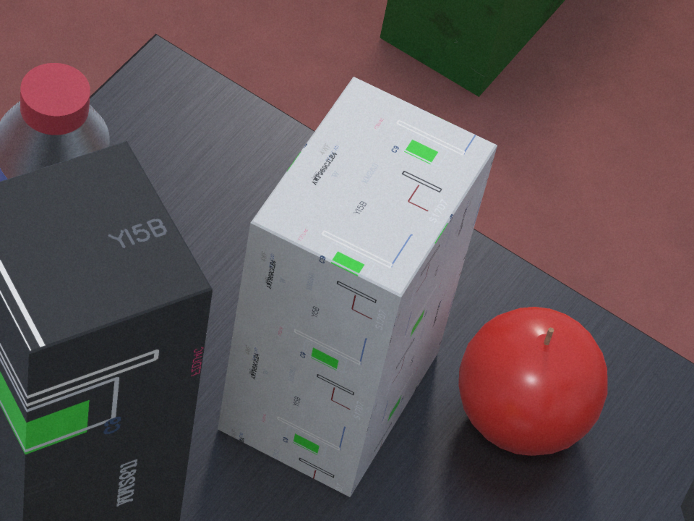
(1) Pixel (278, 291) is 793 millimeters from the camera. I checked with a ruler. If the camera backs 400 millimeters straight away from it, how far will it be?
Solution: 1193 millimeters
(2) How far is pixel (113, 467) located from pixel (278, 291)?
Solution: 81 millimeters
